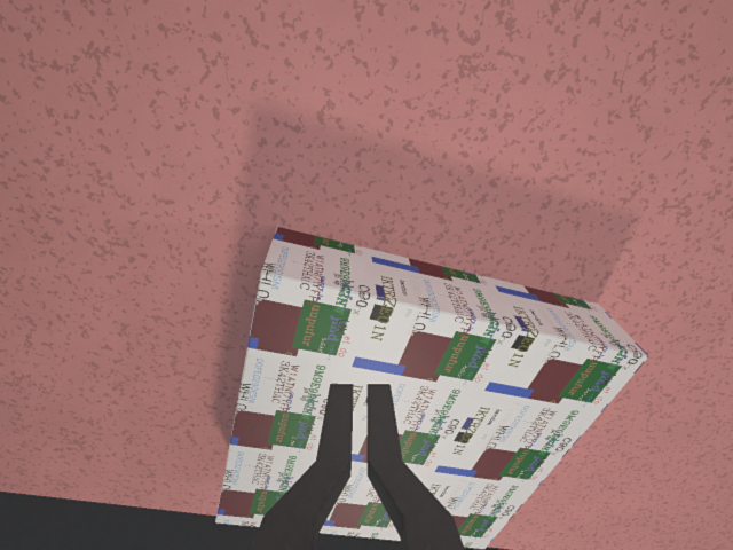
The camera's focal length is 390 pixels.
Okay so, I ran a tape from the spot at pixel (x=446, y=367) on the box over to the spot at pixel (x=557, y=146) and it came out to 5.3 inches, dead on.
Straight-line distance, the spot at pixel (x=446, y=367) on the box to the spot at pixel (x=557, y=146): 5.3 inches.
